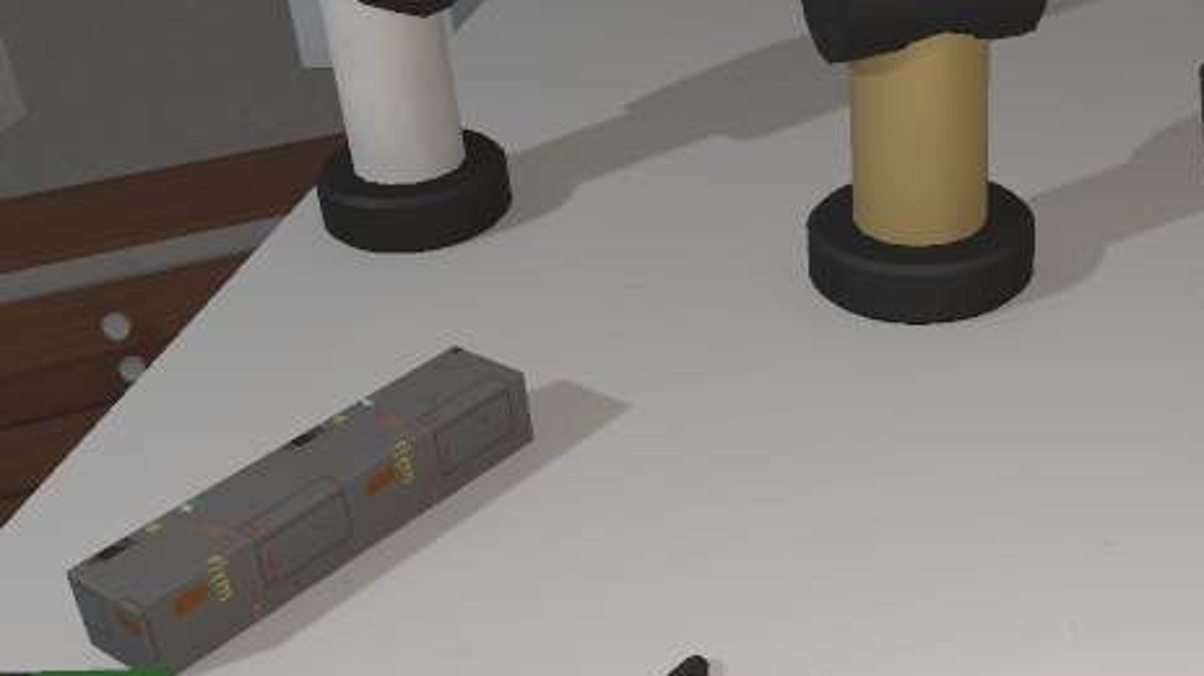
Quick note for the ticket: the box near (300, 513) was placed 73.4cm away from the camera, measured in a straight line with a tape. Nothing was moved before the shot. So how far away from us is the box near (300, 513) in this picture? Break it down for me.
Distance from the camera = 73.4 cm (given)
Answer: 73.4 cm
